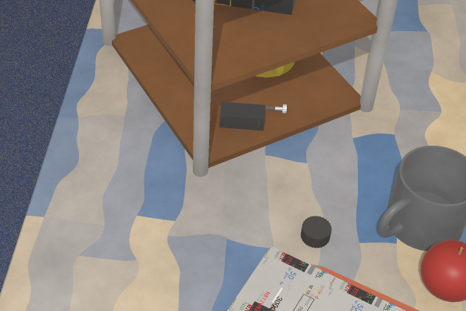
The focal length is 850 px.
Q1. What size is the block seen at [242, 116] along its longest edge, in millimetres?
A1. 57

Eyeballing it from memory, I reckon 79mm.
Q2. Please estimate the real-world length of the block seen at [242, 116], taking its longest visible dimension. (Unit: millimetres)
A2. 57

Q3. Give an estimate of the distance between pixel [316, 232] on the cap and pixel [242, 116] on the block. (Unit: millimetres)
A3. 192

